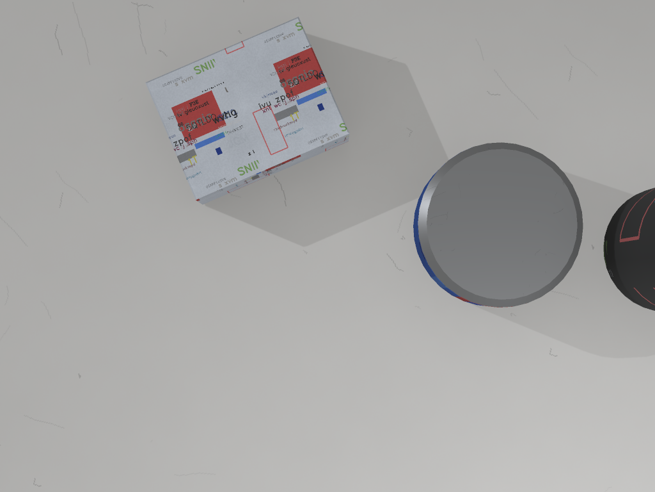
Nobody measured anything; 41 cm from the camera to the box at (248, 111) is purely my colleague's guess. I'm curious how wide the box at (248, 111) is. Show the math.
Depth: about 49.3 cm
Endpoints: (172, 144), (325, 78)
Size in pixels = sqrt((325 - 172)^2 + (144 - 78)^2) = 167 px
Focal length: about 950 px
Physical size = depth * size in pixels / focal length = 49.3 * 167 / 950 = 8.7 cm
